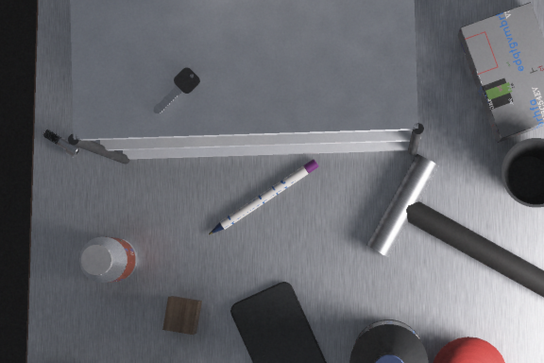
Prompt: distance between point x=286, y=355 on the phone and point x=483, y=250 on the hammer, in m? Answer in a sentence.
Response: They're about 0.23 m apart.

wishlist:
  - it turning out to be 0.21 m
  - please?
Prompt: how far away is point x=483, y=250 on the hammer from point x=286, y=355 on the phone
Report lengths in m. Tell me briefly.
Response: ~0.23 m

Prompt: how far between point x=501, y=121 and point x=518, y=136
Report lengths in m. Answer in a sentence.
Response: I'd say 0.07 m.

